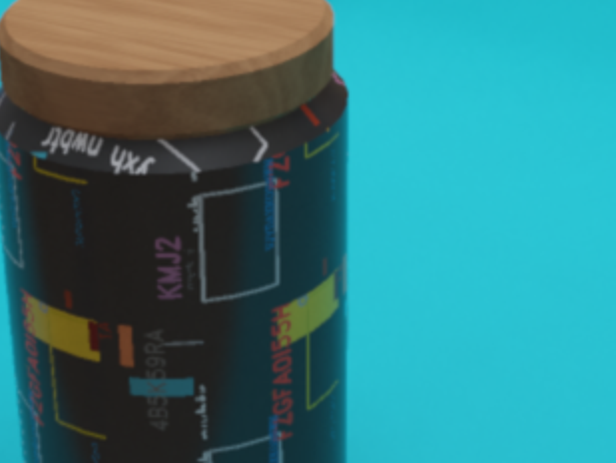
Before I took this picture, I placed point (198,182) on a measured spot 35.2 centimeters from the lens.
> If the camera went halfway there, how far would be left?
17.6 centimeters
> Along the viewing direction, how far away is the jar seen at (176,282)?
36.3 centimeters
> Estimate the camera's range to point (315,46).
36.3 centimeters
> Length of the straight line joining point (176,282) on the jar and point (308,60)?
5.7 centimeters
